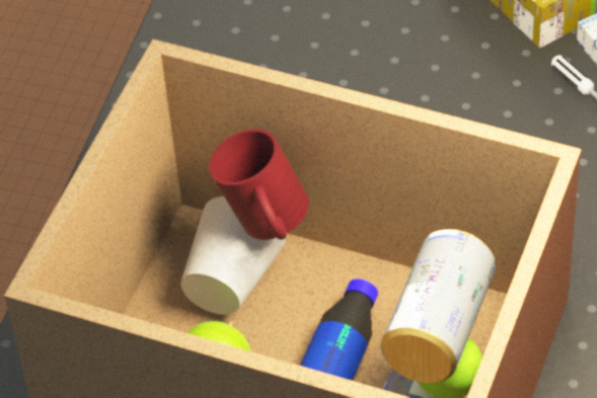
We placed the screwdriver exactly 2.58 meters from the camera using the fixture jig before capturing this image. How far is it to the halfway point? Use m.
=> 1.29 meters
